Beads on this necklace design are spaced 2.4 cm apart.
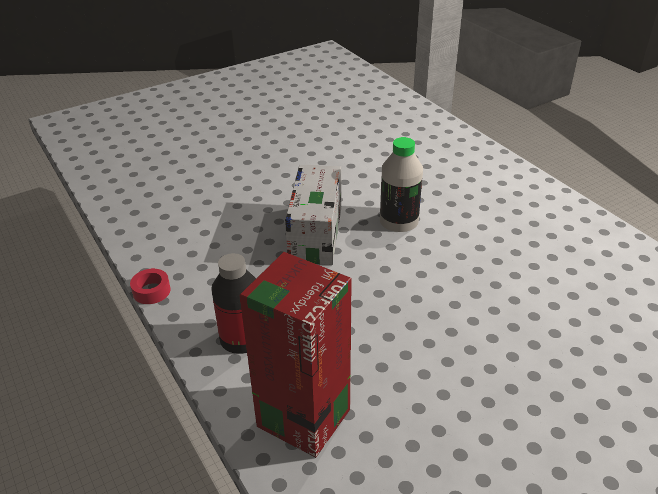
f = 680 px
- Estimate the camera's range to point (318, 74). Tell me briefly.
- The depth of point (318, 74) is 141.1 cm.
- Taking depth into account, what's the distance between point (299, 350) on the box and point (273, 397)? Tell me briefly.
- From point (299, 350) on the box to point (273, 397) it is 9.4 cm.
